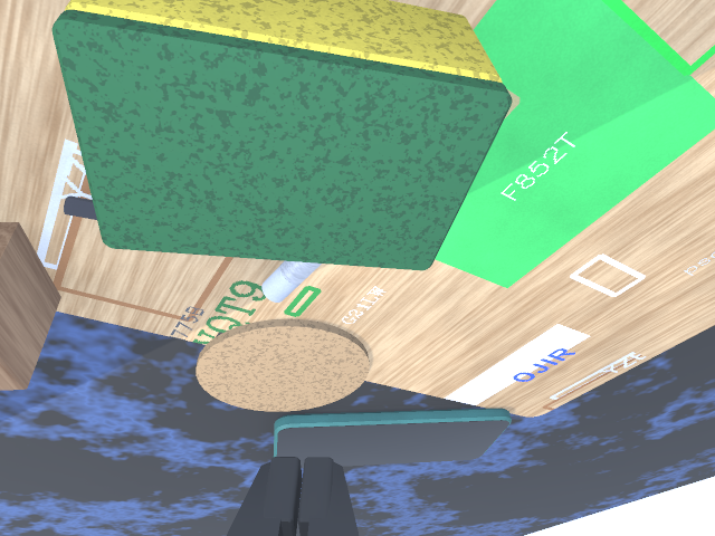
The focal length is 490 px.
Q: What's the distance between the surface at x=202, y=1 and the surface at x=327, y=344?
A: My estimate is 16.2 cm.
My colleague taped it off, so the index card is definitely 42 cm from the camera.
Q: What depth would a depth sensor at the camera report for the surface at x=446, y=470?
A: About 40.3 cm from the camera.
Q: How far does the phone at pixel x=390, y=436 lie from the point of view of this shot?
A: About 31.2 cm.
